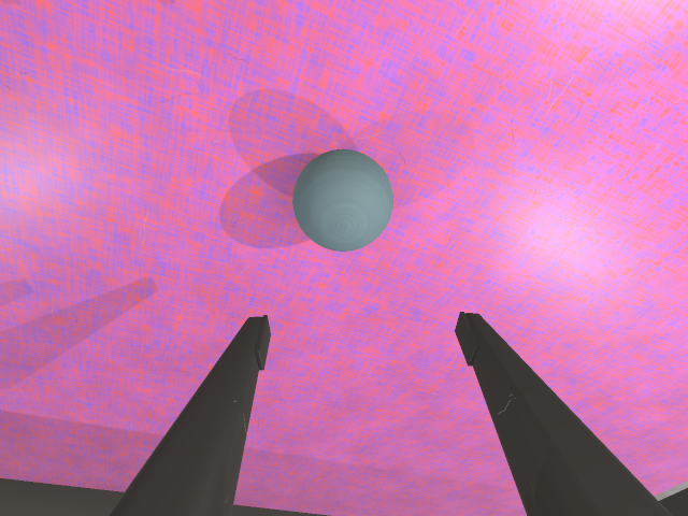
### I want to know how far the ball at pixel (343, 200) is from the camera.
193 millimeters

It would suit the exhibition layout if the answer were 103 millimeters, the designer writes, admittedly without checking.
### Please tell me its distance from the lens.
193 millimeters

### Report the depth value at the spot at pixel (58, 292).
307 millimeters

